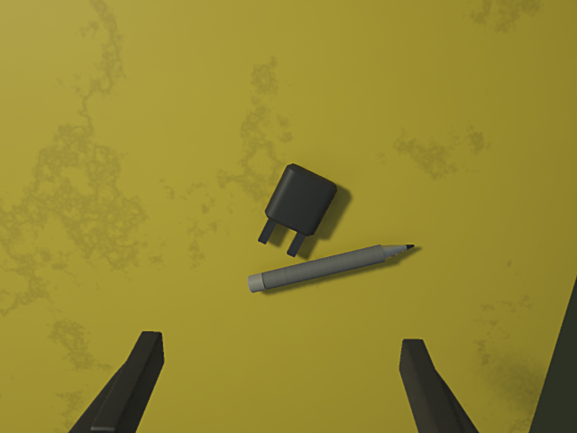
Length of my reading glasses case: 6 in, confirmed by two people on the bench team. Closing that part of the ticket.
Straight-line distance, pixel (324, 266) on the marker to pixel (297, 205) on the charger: 1.9 in.
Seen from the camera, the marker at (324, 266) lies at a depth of 12.7 in.
